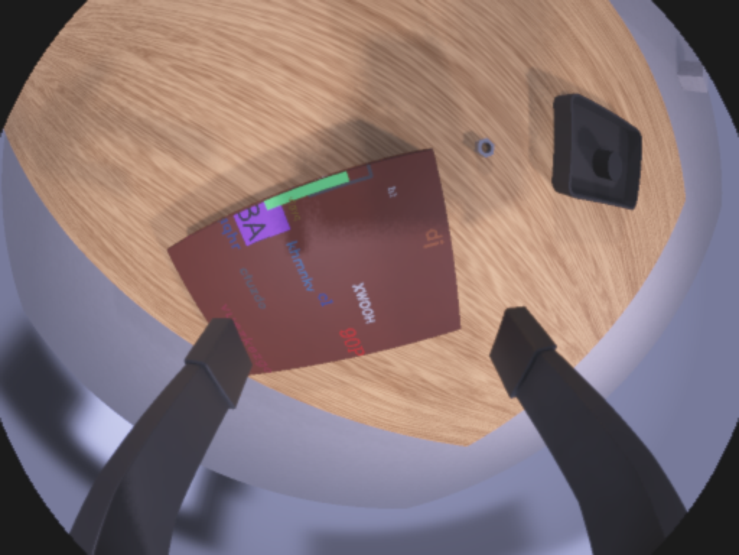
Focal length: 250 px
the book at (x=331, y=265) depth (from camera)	153 mm
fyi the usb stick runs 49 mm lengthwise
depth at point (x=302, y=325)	175 mm
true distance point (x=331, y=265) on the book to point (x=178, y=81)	198 mm
